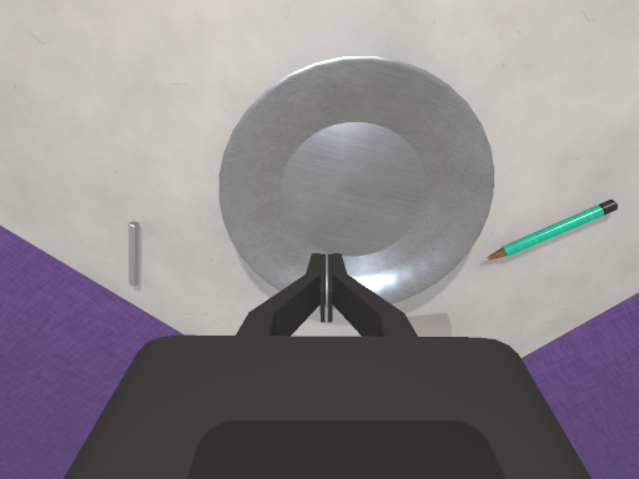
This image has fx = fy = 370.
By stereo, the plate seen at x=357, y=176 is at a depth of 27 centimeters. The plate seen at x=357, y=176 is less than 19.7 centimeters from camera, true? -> no
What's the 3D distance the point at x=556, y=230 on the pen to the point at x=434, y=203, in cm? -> 9.8 centimeters
